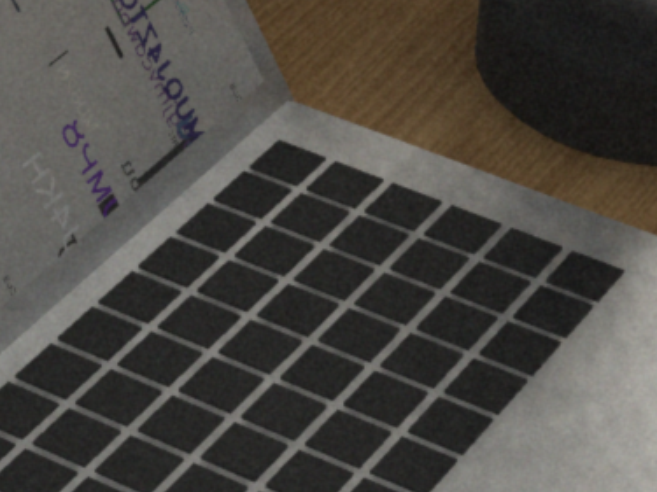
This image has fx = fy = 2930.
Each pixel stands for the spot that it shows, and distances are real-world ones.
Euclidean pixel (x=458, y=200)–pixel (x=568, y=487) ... 12.3 cm
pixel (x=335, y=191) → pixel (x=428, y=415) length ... 10 cm
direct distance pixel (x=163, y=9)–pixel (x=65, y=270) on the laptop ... 8.9 cm
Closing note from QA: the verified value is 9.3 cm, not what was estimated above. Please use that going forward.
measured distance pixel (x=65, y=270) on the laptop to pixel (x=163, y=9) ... 9.3 cm
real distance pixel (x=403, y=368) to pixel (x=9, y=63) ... 14 cm
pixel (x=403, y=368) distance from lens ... 80 cm
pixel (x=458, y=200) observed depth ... 86.6 cm
